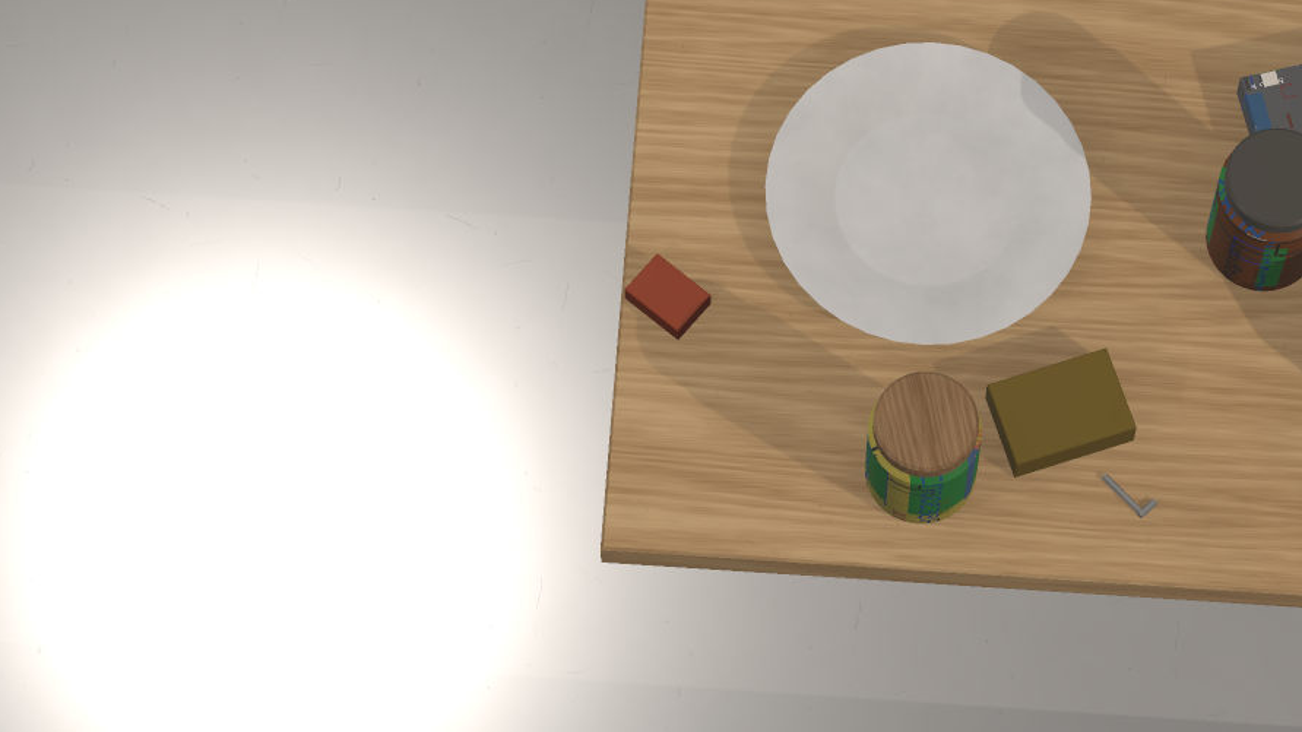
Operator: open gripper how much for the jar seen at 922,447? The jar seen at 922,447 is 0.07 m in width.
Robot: 0.07 m
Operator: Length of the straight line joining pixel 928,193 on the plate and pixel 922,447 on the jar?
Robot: roughly 0.23 m
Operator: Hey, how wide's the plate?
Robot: roughly 0.21 m
